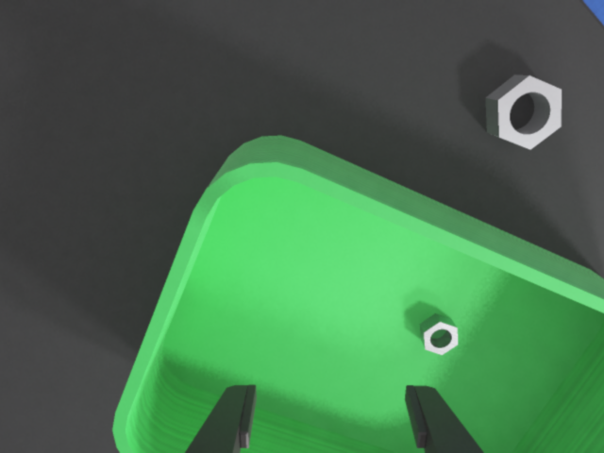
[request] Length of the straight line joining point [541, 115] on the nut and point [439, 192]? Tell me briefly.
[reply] roughly 52 mm
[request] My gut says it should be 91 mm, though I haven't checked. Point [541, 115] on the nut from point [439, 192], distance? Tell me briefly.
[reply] The distance is about 52 mm.
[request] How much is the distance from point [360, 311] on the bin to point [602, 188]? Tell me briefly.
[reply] ~126 mm
